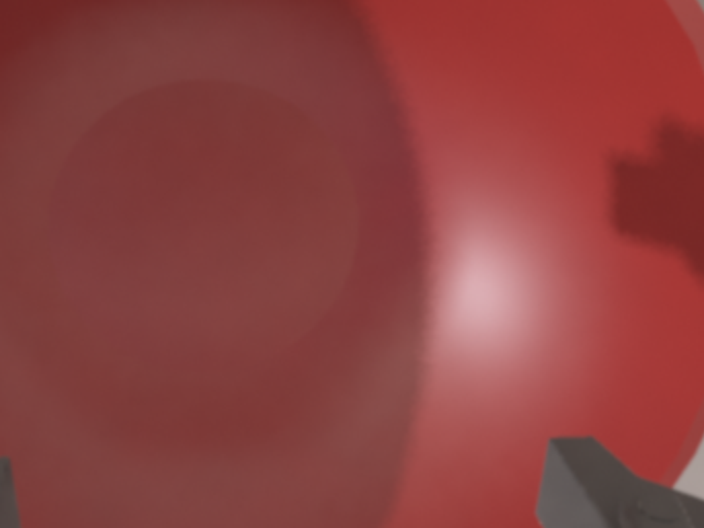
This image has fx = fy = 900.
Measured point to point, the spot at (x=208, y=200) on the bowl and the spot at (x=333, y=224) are 2.7 cm apart.
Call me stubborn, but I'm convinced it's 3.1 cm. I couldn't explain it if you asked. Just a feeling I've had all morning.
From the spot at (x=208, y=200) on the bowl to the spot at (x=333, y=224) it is 2.7 cm.
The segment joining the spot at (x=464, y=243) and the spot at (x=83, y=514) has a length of 10 cm.
